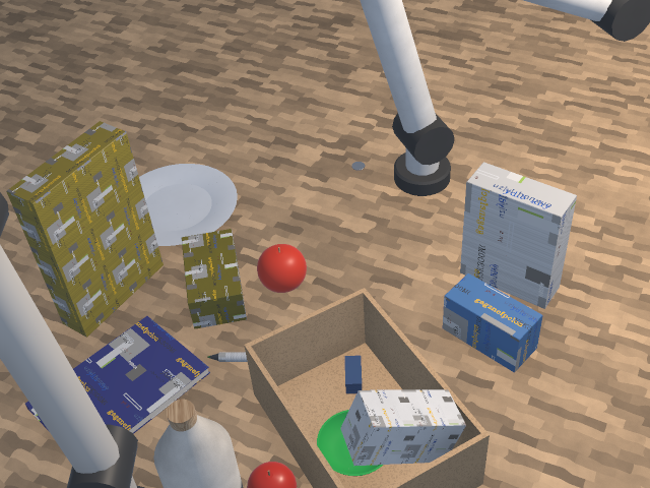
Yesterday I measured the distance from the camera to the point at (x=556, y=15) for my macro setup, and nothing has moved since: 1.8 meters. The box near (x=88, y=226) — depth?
1.16 meters.
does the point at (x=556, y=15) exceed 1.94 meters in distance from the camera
Nope.
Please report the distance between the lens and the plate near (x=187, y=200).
1.44 meters.
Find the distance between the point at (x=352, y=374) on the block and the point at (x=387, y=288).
0.19 meters.
